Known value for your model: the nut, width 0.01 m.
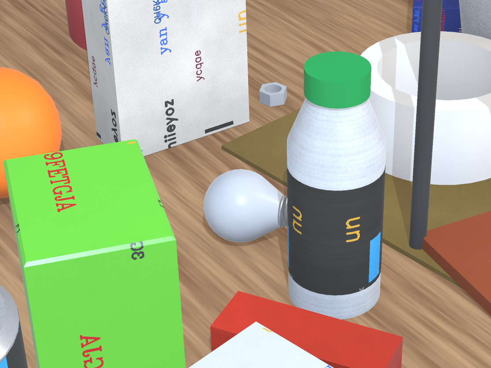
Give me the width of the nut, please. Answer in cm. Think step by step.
Physical span ≈ 1.0 cm, as given
No estimate is needed, so the answer is 1.0 cm.
